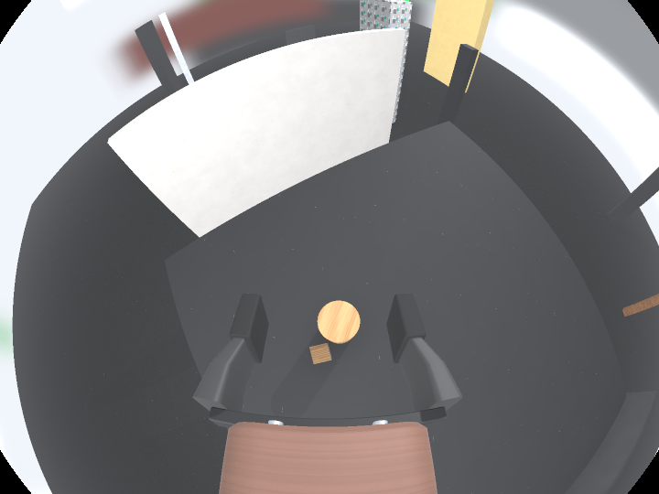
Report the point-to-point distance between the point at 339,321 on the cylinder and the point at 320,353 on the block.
79mm
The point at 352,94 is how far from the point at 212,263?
590mm
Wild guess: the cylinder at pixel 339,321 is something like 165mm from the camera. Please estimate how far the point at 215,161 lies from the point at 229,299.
388mm
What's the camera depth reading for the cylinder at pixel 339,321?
274mm
